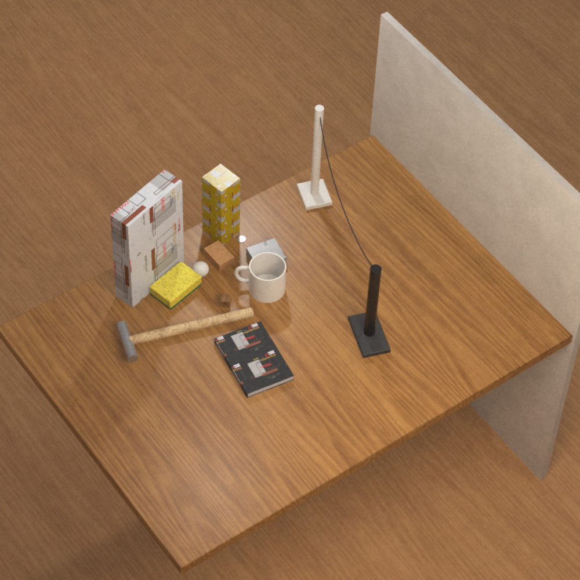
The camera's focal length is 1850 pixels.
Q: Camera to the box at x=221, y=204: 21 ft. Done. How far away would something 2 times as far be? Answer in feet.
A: 42
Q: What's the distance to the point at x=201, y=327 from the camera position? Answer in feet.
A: 20.8
